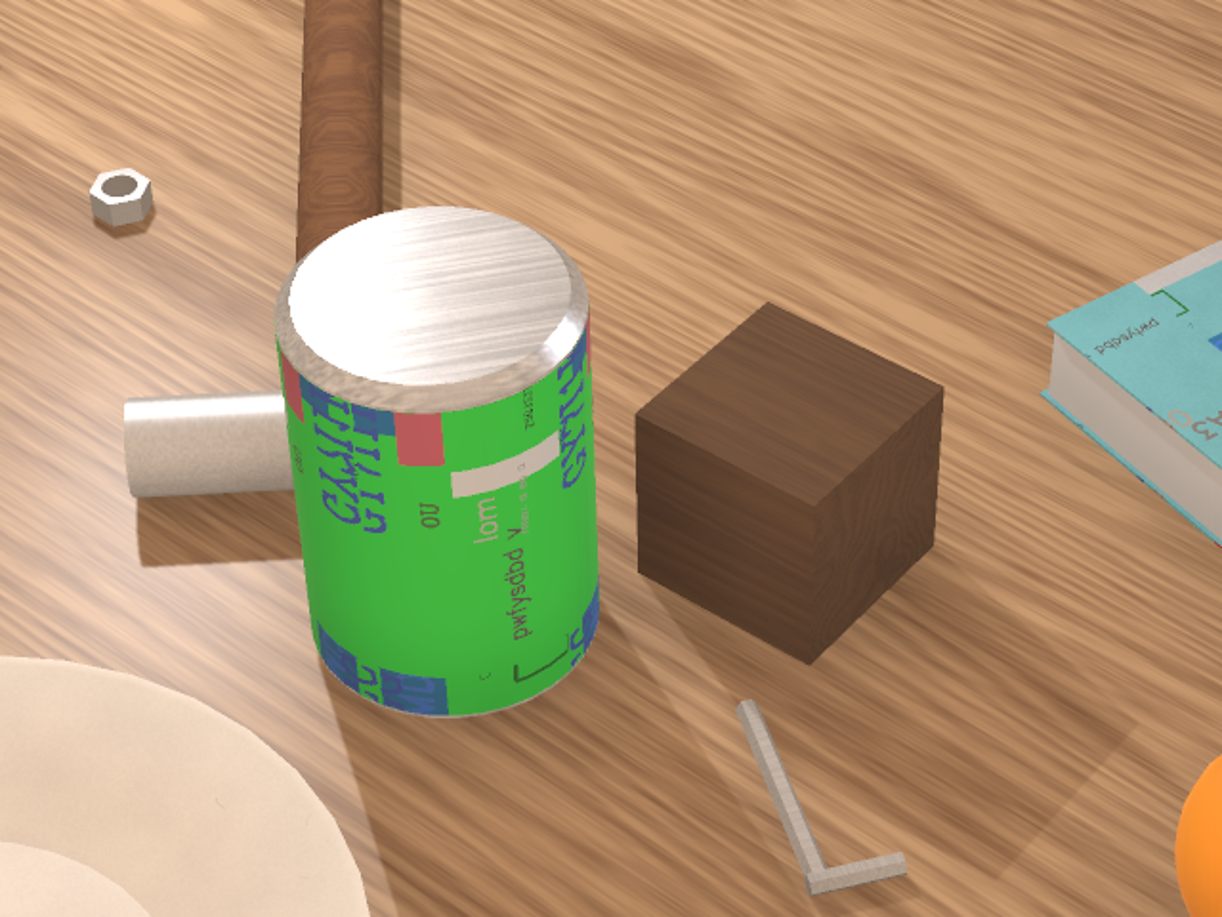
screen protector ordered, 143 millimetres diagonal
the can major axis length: 126 millimetres
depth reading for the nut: 926 millimetres
